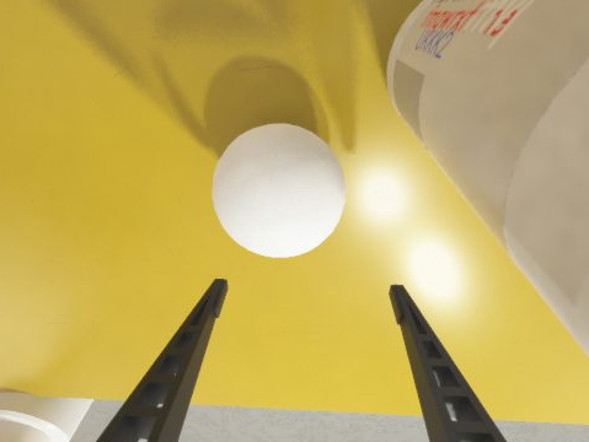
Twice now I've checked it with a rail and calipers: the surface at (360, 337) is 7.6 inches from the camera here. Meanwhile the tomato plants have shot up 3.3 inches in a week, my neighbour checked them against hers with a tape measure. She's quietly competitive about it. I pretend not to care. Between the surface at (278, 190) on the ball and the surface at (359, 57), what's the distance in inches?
2.3 inches

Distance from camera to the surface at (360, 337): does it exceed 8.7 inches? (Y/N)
N

